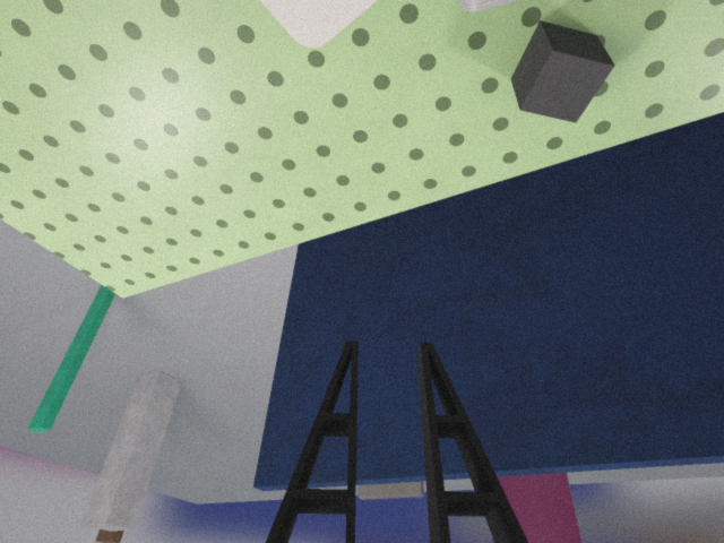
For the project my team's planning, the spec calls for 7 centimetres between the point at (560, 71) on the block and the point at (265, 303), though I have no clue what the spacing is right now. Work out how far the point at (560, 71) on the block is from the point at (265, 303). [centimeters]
My estimate is 170.3 centimeters.
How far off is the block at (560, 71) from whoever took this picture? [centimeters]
19.1 centimeters or so.
